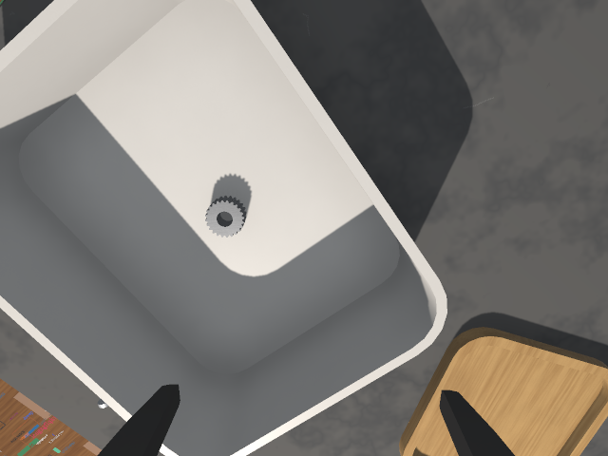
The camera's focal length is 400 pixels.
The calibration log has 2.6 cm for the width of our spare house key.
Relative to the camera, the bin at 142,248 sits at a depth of 27 cm.
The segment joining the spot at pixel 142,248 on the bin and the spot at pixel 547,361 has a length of 31 cm.
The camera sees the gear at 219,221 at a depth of 25 cm.
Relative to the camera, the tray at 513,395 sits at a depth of 31 cm.
